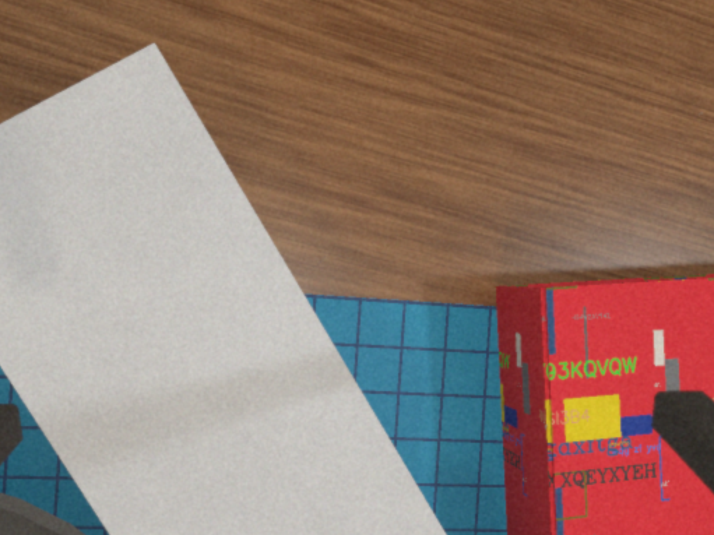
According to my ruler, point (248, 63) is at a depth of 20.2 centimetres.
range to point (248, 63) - 20.2 centimetres
